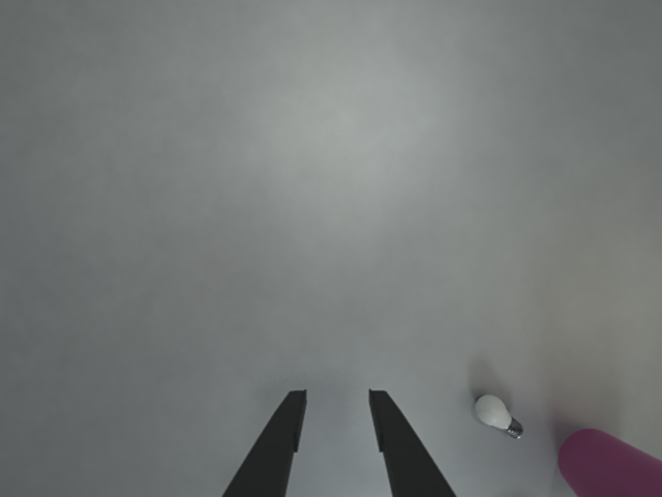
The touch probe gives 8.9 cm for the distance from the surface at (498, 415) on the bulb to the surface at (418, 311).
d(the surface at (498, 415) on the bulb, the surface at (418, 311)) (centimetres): 8.9
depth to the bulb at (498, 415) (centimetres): 24.7
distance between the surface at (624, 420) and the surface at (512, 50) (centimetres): 29.4
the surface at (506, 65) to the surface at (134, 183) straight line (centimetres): 29.4
